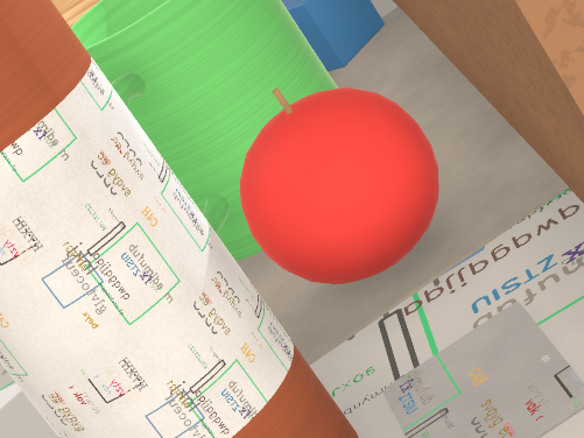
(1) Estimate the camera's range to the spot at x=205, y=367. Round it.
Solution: Approximately 55 cm
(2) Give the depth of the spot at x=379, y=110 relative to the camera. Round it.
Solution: Approximately 68 cm
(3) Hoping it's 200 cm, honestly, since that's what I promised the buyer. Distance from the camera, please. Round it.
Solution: Approximately 68 cm
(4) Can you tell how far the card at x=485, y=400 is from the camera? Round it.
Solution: Approximately 57 cm
